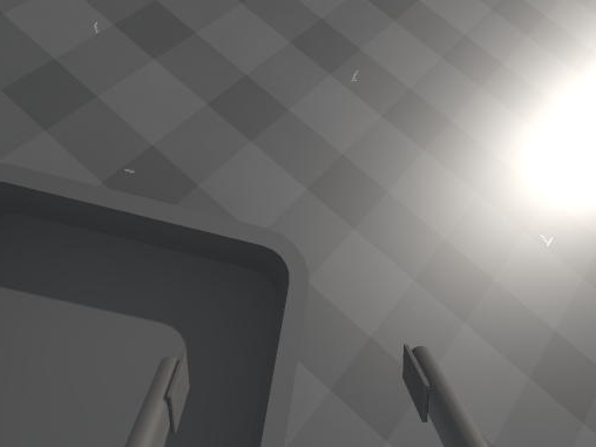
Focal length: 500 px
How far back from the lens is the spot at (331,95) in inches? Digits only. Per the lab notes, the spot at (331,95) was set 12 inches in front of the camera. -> 12
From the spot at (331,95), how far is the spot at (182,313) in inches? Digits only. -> 6.3
